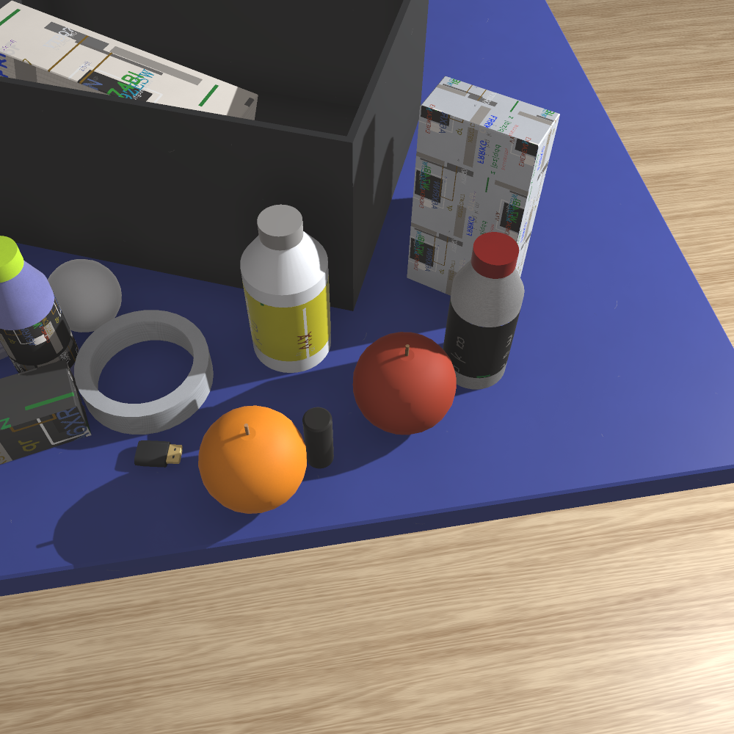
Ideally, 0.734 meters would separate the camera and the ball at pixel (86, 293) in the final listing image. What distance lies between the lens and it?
0.608 meters

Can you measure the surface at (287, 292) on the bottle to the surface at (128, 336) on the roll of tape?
0.156 meters

